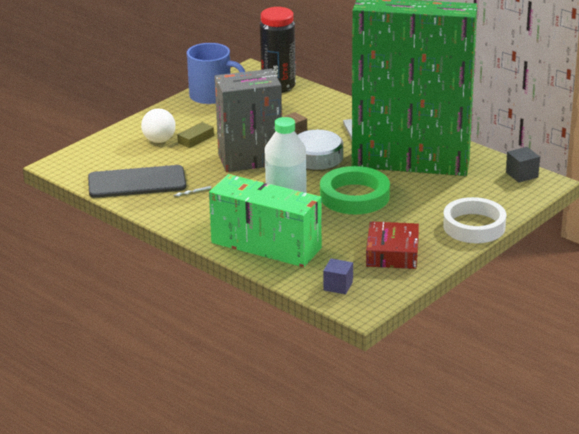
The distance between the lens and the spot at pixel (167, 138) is 2.54 metres.
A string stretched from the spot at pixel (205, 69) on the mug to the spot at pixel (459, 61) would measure 0.51 metres.
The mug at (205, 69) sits 2.65 metres from the camera.
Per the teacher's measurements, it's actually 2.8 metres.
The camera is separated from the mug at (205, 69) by 2.8 metres.
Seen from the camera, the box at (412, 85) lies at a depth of 2.52 metres.
